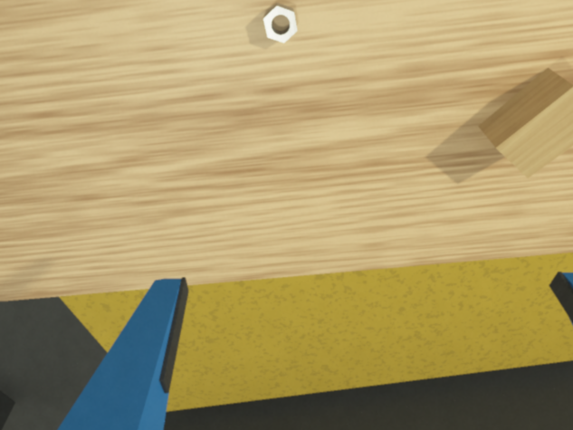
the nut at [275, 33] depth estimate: 0.27 meters
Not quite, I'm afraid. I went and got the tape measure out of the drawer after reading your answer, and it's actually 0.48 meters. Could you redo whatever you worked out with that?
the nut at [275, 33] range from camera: 0.48 meters
